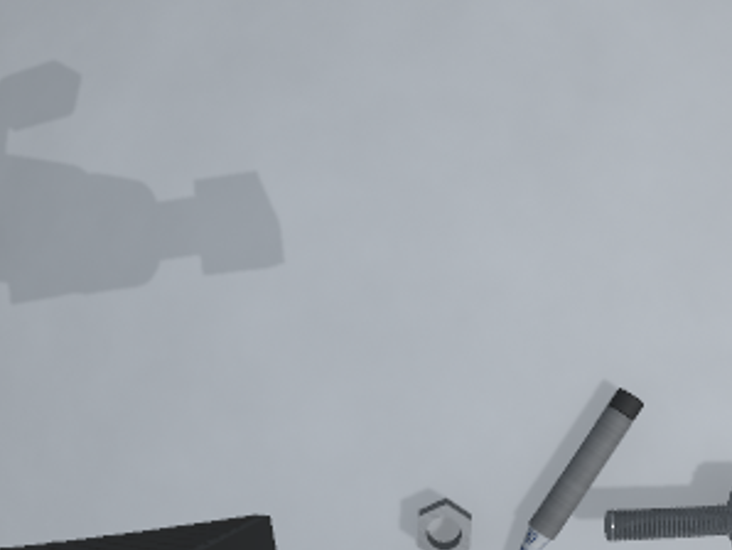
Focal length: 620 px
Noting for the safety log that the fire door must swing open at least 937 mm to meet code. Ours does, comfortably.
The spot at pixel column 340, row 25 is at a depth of 326 mm.
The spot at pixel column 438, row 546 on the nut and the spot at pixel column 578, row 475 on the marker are 76 mm apart.
